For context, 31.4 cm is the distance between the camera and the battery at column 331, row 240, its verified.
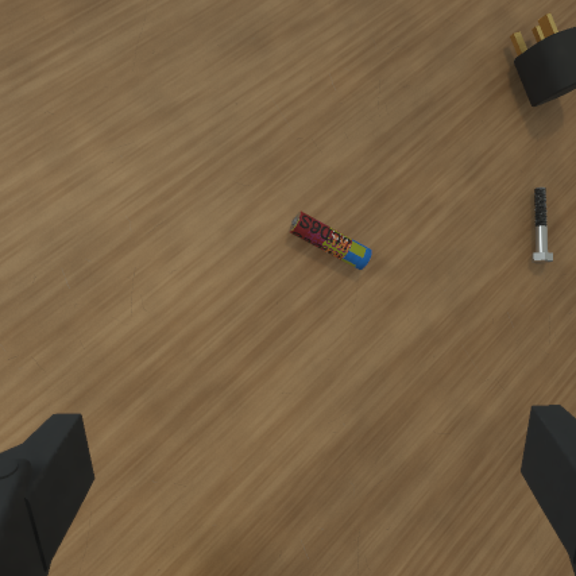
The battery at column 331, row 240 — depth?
31.4 cm.
